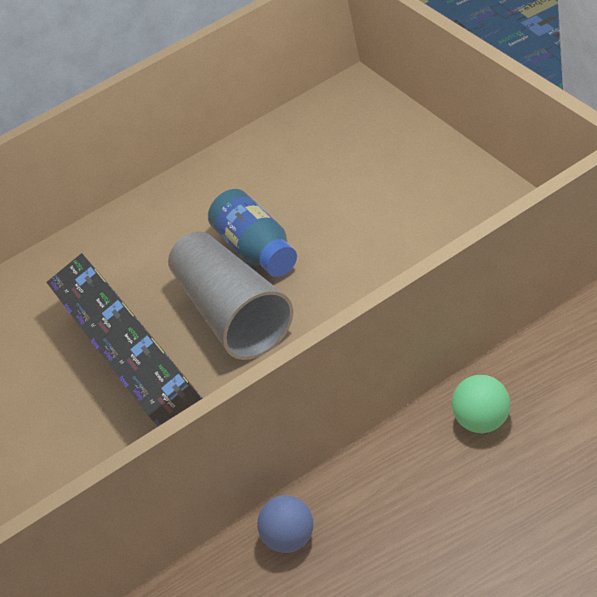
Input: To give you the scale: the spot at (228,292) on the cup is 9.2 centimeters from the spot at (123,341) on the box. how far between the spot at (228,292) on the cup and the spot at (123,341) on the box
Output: That's given as 9.2 centimeters.
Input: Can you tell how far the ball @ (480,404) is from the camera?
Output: 90.3 centimeters from the camera.
